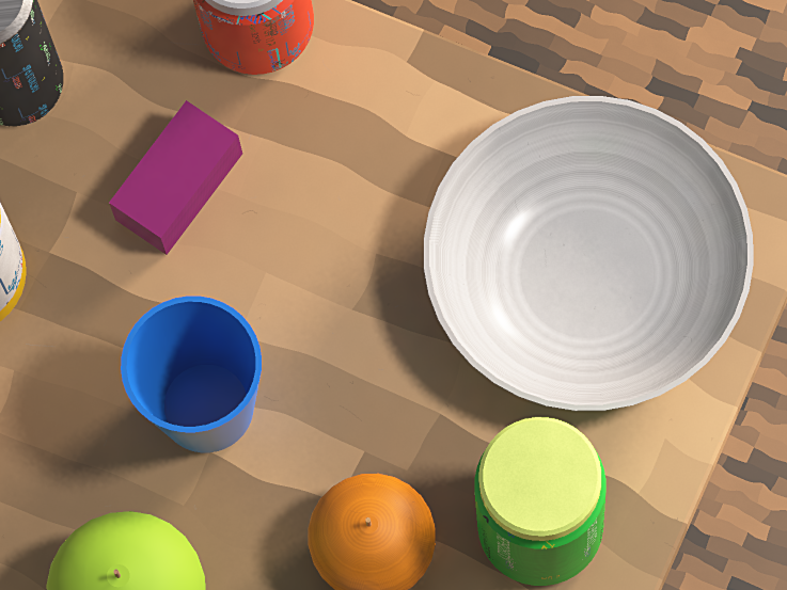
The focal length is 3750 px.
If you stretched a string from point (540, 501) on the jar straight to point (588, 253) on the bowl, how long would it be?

0.6 ft.

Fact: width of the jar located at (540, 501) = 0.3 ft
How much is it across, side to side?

0.3 ft.

